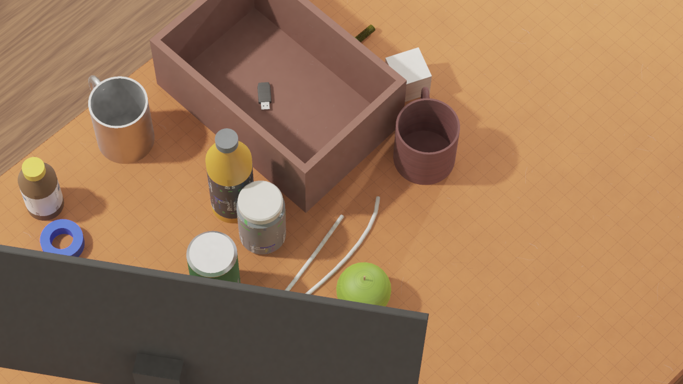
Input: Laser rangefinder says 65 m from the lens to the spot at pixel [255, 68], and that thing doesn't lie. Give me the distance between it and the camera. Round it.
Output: I think there's been a mix-up: it looks like 2.4 m, not 65 m.
